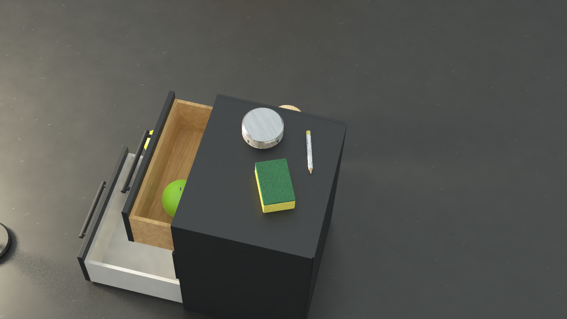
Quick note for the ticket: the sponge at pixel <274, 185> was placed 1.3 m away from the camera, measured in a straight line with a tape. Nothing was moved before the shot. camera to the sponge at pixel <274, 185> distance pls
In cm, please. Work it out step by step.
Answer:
Distance from the camera = 130.0 cm (from the question)
So the depth is 130.0 cm.
